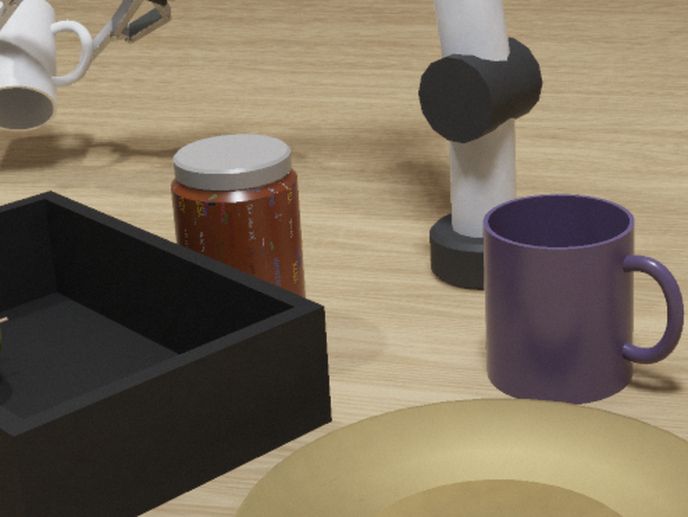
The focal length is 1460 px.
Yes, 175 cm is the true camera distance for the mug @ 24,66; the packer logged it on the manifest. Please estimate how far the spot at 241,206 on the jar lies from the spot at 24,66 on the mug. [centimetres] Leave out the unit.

58

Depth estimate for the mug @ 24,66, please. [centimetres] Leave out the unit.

175

